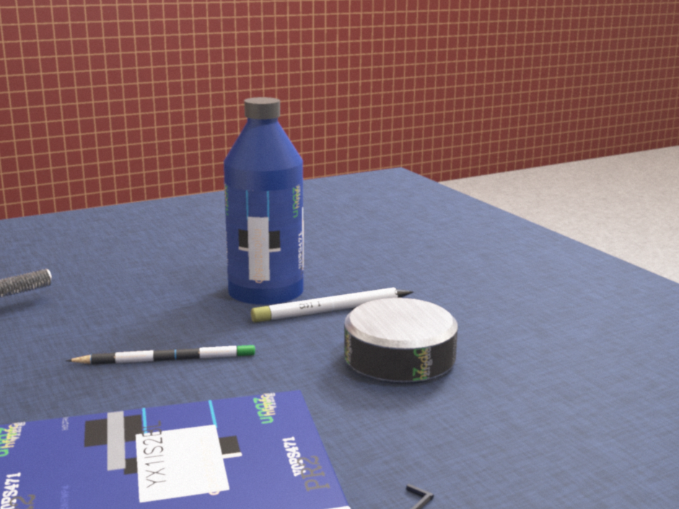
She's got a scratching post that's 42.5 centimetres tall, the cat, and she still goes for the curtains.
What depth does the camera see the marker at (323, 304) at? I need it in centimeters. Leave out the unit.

74.7

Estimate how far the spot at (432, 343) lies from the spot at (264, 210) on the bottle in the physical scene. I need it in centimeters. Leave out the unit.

20

